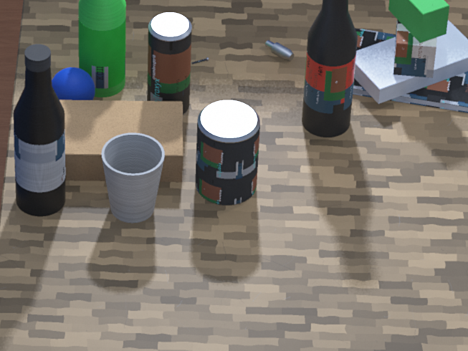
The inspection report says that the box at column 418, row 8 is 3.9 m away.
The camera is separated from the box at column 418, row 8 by 3.9 m.
